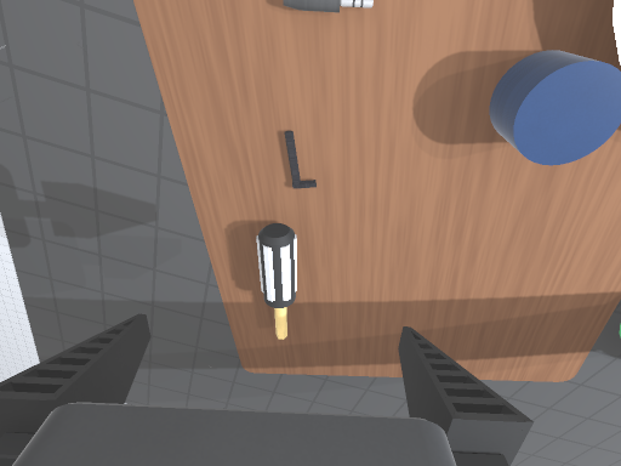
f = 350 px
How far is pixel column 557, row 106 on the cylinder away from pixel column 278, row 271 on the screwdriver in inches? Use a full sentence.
Between pixel column 557, row 106 on the cylinder and pixel column 278, row 271 on the screwdriver, the distance is 6.3 inches.
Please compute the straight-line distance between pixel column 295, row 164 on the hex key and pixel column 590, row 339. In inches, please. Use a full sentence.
The 3D distance between pixel column 295, row 164 on the hex key and pixel column 590, row 339 comes to 9.9 inches.
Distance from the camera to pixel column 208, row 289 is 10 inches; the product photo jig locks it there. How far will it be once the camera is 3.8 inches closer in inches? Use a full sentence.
That would be 6.2 inches.
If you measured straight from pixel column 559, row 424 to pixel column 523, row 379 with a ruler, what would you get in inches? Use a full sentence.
In the real scene, pixel column 559, row 424 and pixel column 523, row 379 are separated by 3.2 inches, point to point.
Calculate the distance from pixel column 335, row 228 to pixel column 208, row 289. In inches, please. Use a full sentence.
The direct distance between pixel column 335, row 228 and pixel column 208, row 289 works out to 4.2 inches.
